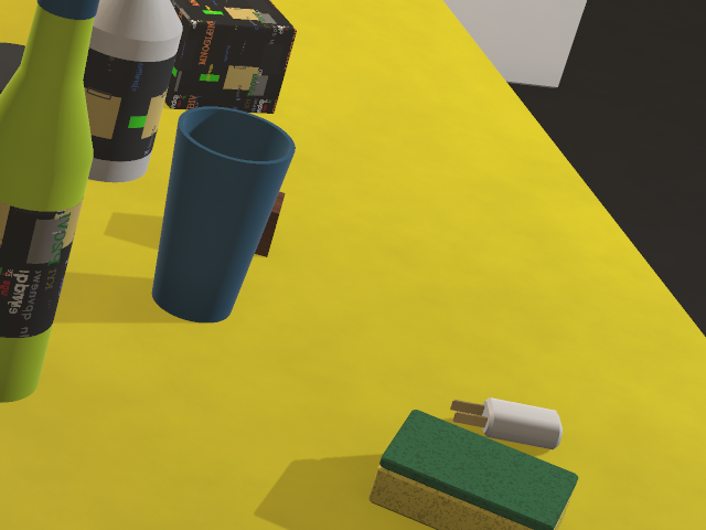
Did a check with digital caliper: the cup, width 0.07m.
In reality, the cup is 0.07m wide.
